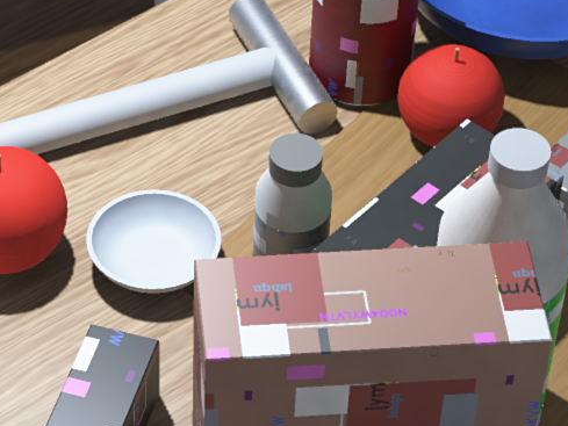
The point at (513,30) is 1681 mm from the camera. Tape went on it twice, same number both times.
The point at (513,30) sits 1681 mm from the camera.
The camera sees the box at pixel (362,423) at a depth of 1206 mm.
